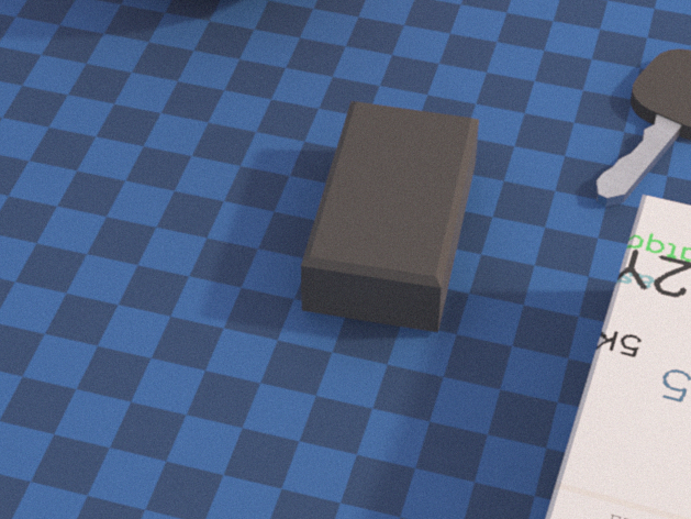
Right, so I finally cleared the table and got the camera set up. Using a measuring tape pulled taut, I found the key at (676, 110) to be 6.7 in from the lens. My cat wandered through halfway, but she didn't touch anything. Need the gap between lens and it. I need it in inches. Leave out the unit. 6.7
